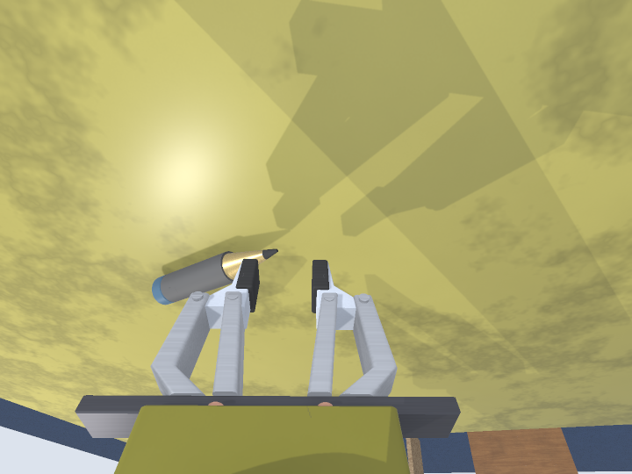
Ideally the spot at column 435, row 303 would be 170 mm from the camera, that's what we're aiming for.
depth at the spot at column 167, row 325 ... 272 mm
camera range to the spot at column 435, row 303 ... 226 mm
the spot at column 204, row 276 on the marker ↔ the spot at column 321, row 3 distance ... 143 mm
